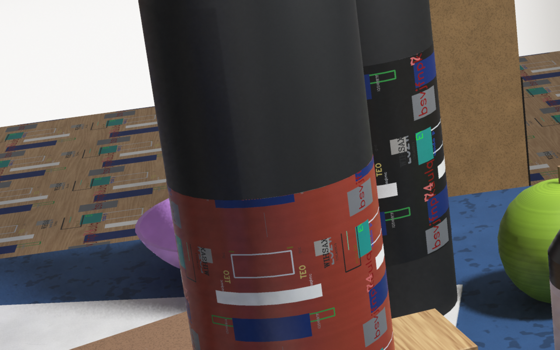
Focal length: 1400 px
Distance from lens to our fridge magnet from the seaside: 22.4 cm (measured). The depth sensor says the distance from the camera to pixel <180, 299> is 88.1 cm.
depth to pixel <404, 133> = 76.4 cm
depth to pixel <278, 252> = 55.7 cm
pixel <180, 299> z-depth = 88.1 cm
